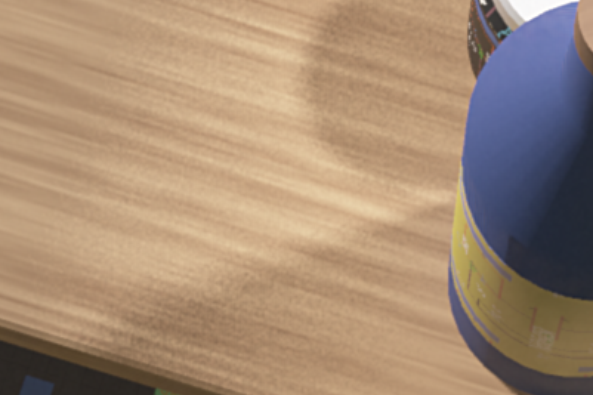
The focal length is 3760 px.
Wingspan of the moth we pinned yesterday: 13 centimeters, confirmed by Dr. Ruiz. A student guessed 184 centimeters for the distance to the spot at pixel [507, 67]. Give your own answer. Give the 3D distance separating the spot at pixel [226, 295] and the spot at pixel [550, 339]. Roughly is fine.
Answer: around 14 centimeters
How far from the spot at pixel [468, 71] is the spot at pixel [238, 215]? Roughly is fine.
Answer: around 9 centimeters
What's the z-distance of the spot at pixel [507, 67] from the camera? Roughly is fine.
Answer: around 99 centimeters
